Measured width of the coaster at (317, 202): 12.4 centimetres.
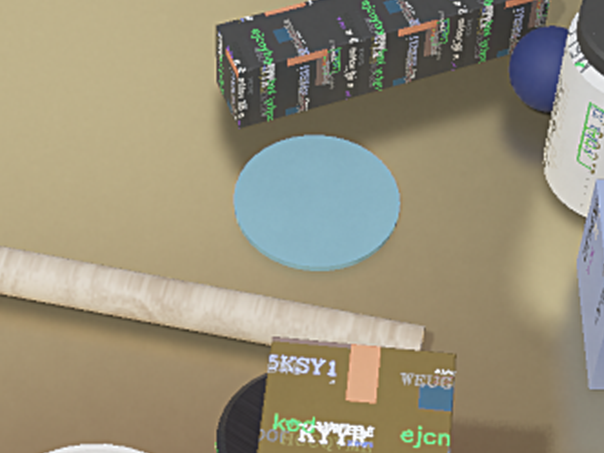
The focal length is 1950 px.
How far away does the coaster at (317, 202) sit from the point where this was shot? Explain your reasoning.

Actual size = 12.4 cm (from the question)
Edges: (235, 202), (399, 202)
Size in pixels = 399 - 235 = 164 px
Distance from the camera = focal length × actual size / size in pixels = 1950 × 12.4 / 164 = 147.4 cm
